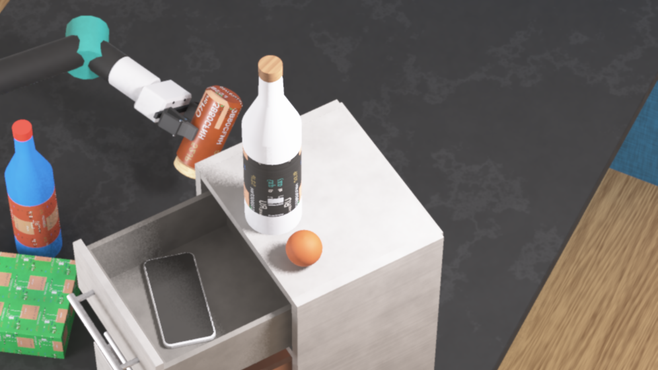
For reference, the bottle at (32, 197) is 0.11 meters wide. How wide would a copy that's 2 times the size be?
0.22 meters
